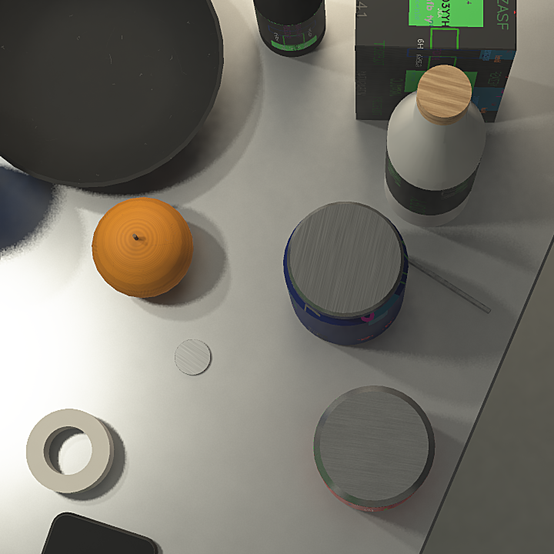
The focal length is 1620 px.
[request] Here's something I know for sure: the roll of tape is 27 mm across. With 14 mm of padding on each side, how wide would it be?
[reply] 55 mm
